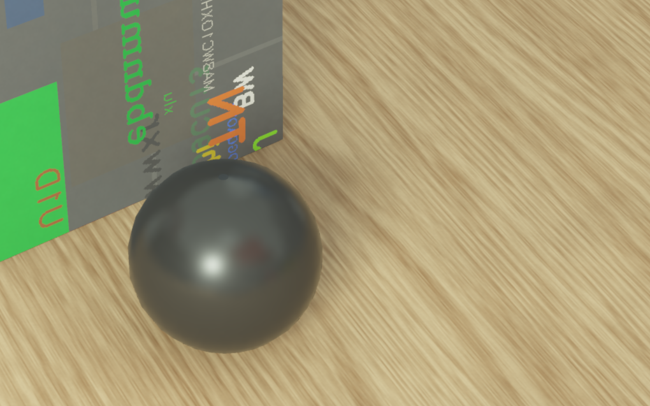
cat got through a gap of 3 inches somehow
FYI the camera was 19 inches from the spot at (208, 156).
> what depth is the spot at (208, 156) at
19 inches, as you mentioned.
